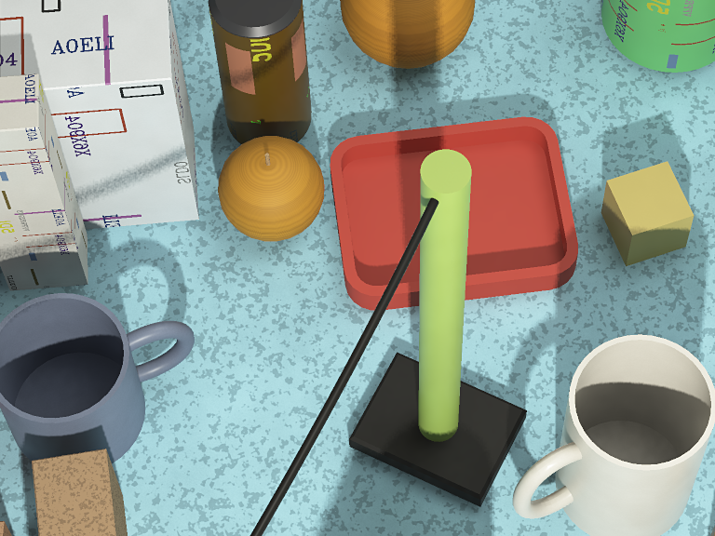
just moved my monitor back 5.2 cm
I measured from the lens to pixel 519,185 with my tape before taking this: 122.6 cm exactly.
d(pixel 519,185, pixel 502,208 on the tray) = 1.9 cm
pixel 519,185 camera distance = 122.6 cm
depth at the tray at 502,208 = 121.9 cm
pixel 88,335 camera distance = 115.7 cm
